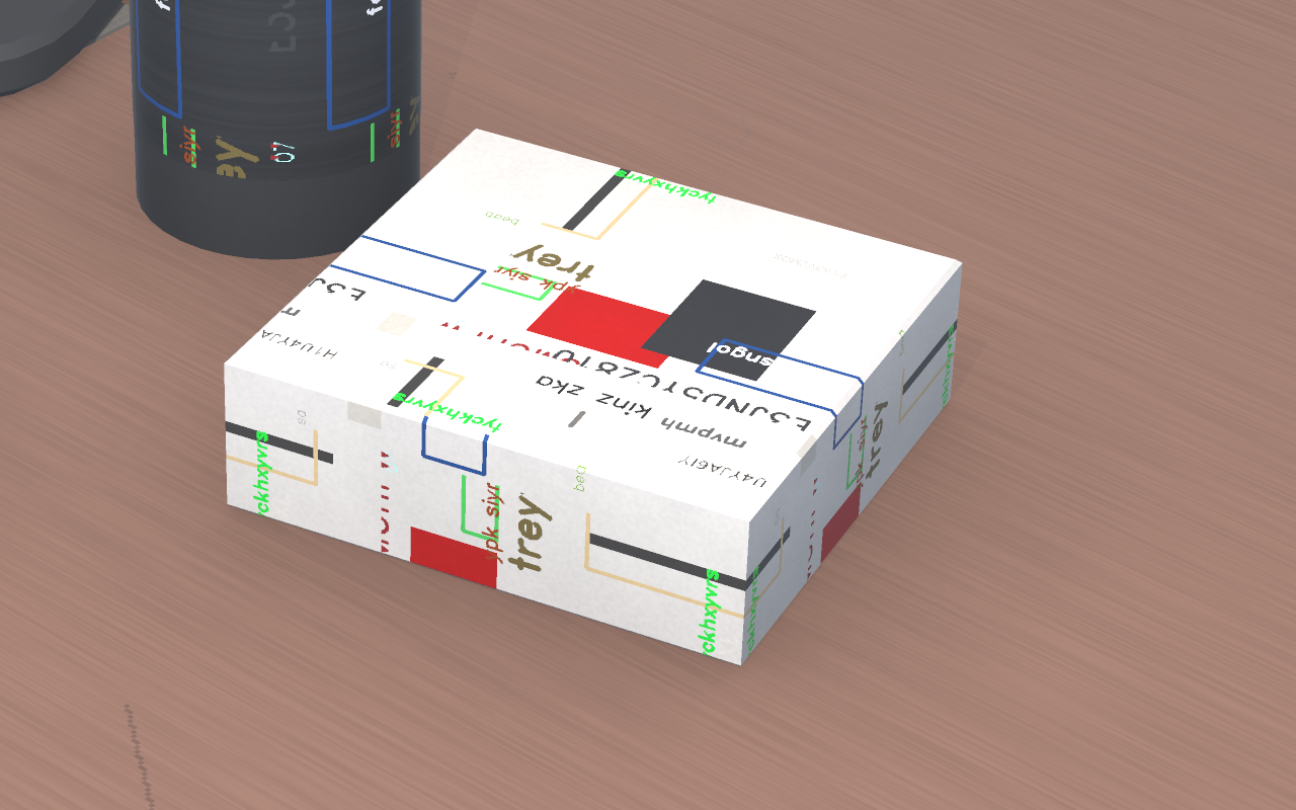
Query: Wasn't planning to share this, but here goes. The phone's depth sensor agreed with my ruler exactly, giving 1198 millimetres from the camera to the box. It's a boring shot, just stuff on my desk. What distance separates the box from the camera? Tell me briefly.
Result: 1198 millimetres, as you mentioned.
